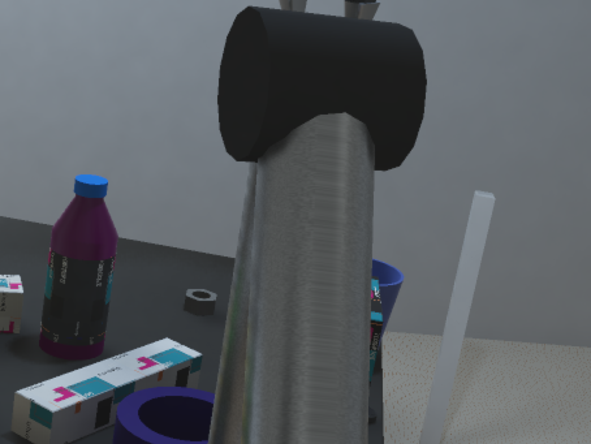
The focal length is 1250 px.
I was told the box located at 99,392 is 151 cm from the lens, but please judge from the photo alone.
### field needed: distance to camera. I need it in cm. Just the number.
102.8

